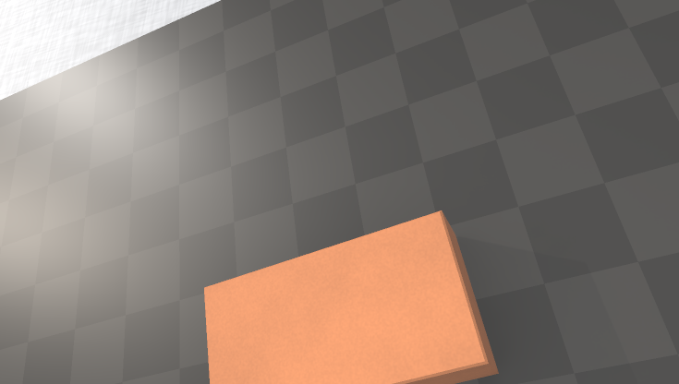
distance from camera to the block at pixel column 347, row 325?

15 cm or so.

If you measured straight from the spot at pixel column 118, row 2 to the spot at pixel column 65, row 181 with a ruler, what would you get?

Looks like 11 cm.

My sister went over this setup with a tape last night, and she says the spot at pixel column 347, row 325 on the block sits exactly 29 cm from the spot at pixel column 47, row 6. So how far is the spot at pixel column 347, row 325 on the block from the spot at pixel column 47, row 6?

It comes to 29 cm.

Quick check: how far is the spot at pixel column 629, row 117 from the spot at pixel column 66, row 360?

I get 22 cm.

